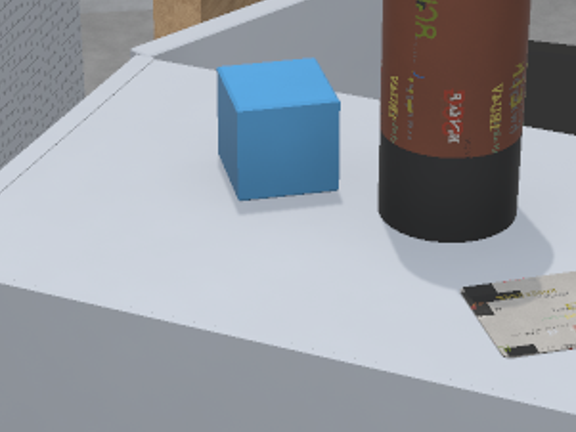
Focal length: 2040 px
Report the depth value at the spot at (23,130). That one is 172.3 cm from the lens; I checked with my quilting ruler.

I'll go with the given 172.3 cm.

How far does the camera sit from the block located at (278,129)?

87.2 cm.

